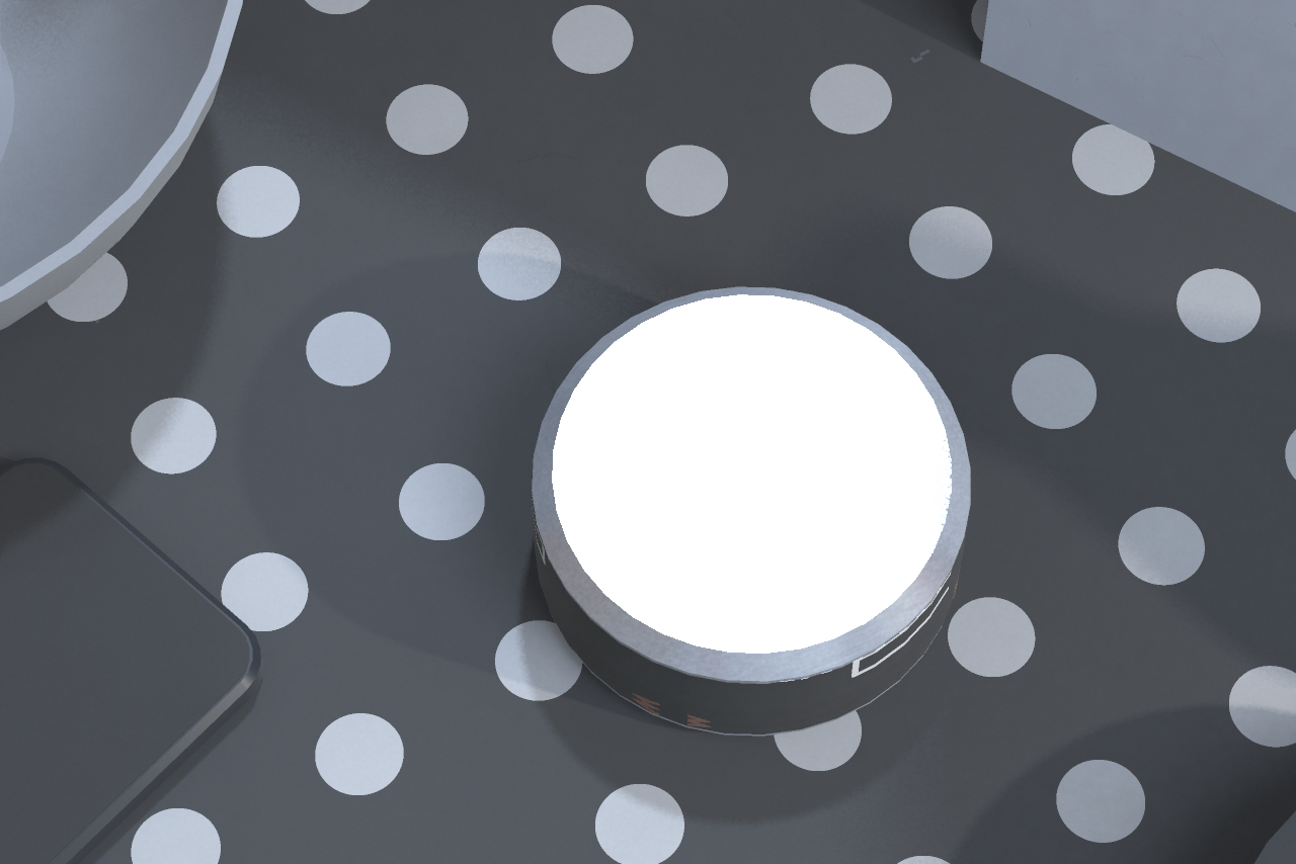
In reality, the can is 0.08 metres wide.
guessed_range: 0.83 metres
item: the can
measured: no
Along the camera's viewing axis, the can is 0.79 metres out.
